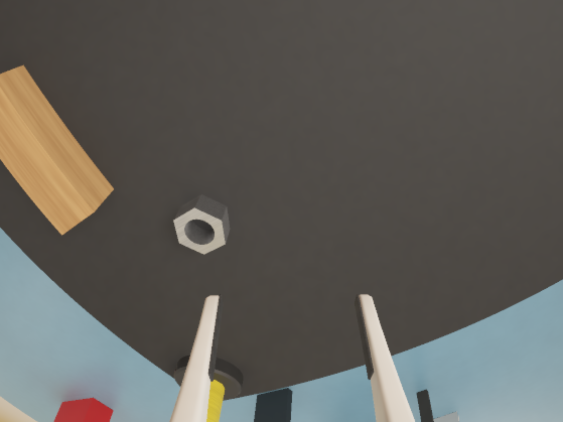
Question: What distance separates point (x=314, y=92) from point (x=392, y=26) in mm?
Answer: about 68 mm

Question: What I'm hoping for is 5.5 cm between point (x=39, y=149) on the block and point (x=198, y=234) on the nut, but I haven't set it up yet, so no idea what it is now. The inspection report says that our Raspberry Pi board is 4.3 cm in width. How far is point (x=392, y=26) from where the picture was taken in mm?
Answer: about 189 mm

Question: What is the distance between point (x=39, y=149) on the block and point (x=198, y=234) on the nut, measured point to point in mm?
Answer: about 145 mm

